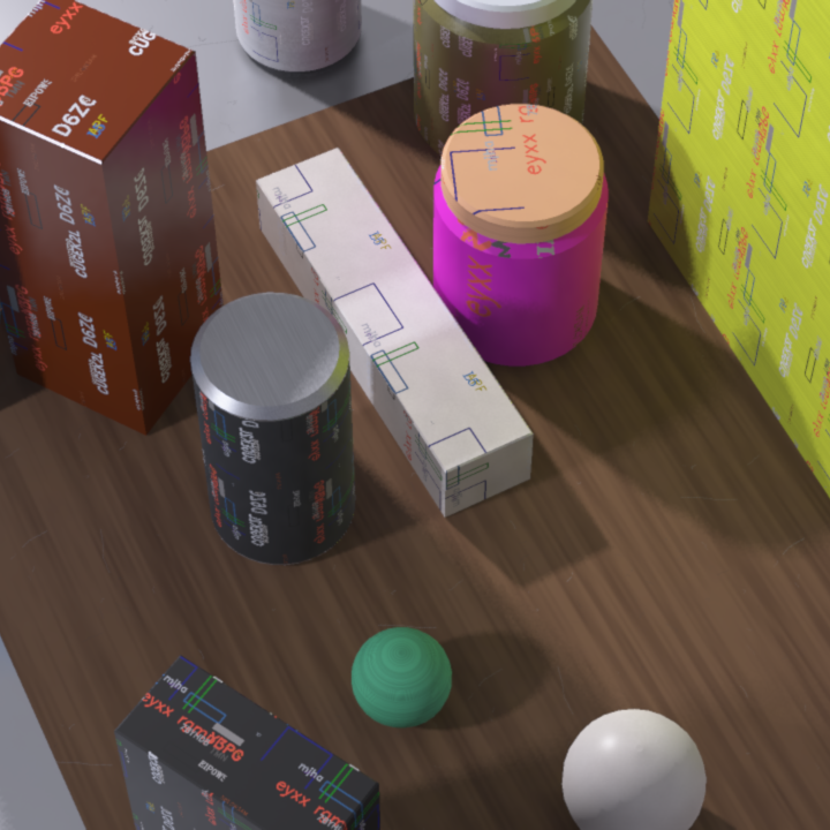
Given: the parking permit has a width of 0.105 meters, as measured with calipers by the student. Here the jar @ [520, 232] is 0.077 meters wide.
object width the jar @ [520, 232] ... 0.077 meters
